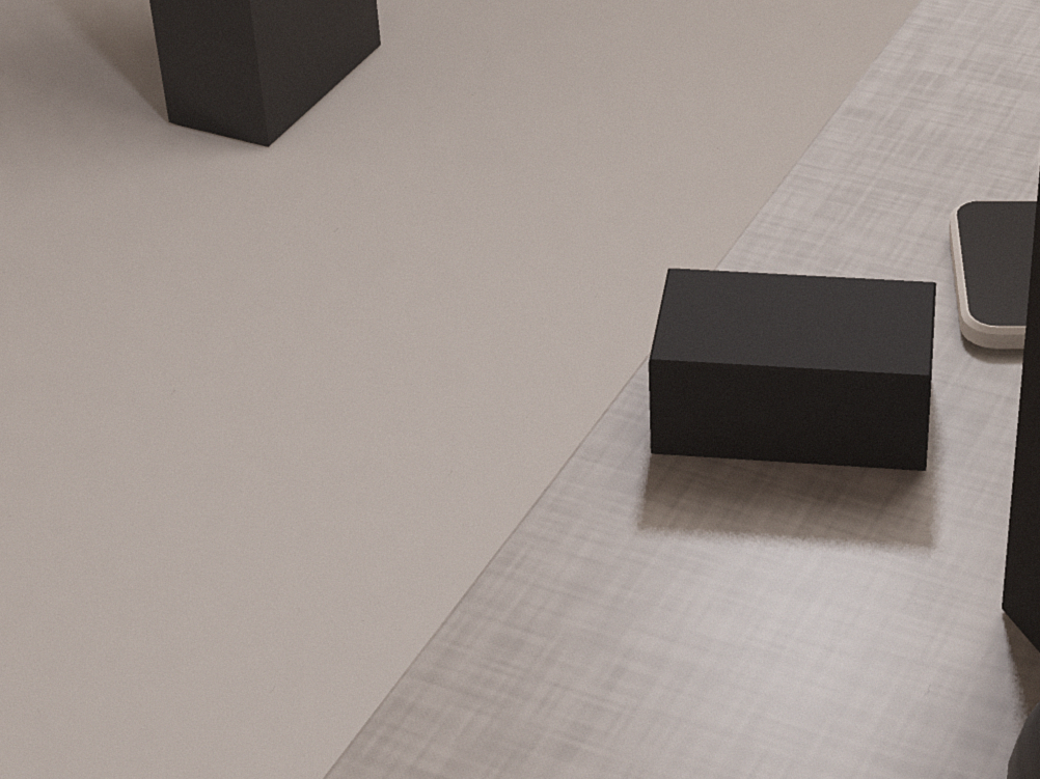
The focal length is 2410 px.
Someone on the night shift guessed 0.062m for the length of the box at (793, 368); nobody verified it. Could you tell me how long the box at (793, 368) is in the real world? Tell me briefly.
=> close to 0.075m
